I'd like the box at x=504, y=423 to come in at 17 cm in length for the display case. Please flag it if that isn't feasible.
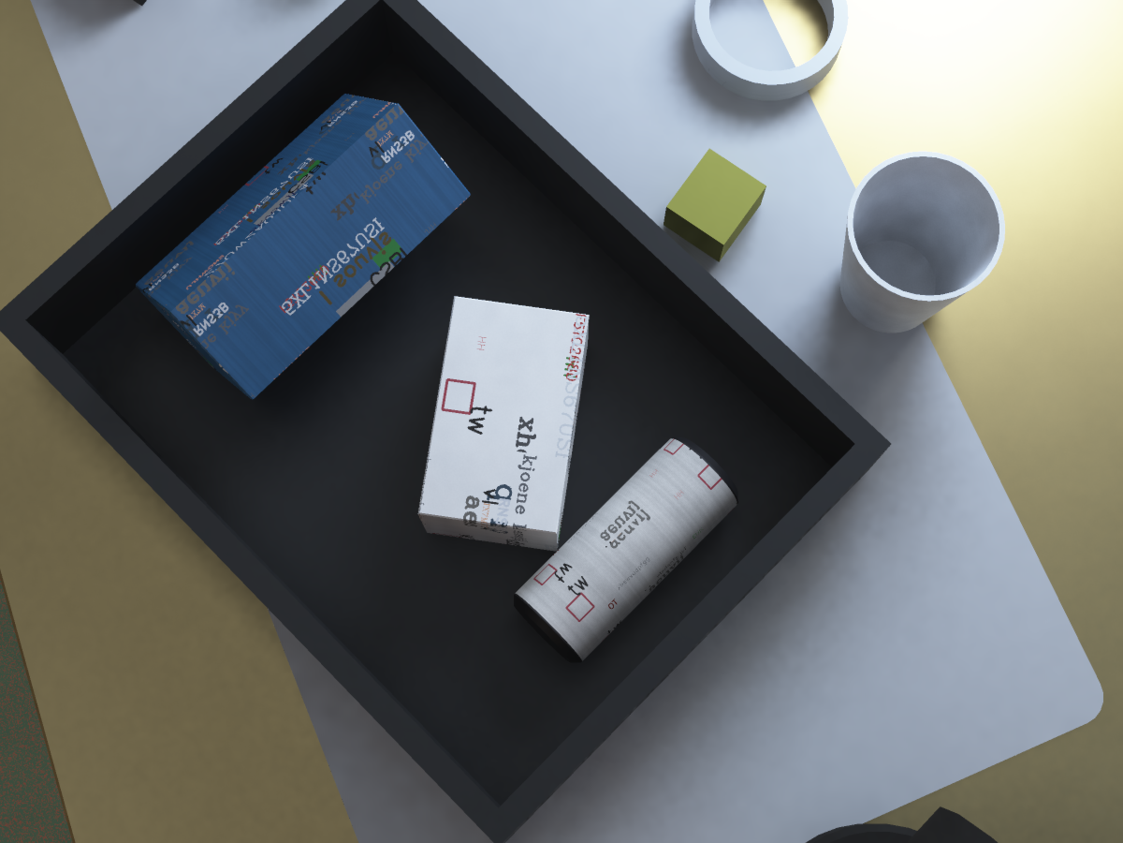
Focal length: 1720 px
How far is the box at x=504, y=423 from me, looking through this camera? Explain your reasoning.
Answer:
Real size: about 13.2 cm
Endpoints: (486, 540), (521, 306)
Size in the image = sqrt((521 - 486)^2 + (540 - 306)^2) = 237 px
Distance from the camera = focal length * real size / size in the image = 1720 * 13.2 / 237 = 95.8 cm
